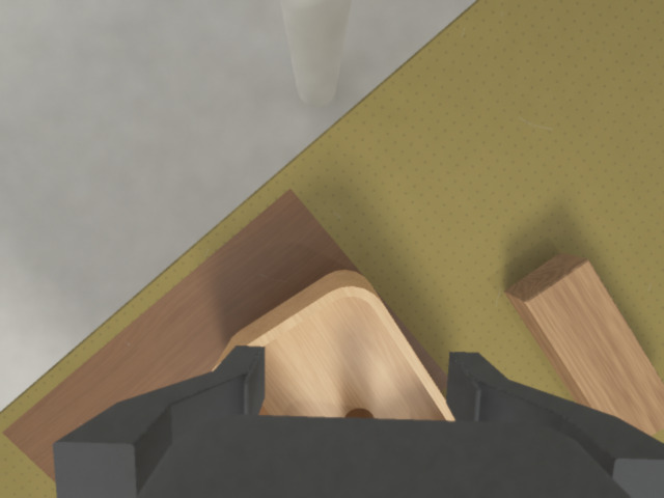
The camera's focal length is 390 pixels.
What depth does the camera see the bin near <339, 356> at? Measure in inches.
Approximately 12.4 inches.
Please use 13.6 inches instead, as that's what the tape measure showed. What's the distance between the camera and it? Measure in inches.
You said it's 13.6 inches.
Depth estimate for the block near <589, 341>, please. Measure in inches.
Depth: 12.4 inches.
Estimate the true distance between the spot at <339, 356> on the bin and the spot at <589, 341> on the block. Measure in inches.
It comes to 8.1 inches.
